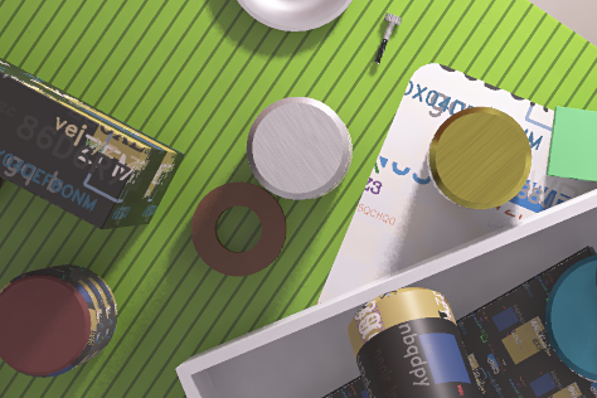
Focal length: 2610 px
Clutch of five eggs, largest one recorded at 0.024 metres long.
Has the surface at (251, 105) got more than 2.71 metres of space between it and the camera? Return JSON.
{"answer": false}
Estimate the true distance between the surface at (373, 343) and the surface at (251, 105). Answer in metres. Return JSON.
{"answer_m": 0.22}
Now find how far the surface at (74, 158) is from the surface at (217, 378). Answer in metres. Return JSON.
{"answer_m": 0.33}
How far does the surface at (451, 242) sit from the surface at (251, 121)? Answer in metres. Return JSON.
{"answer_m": 0.16}
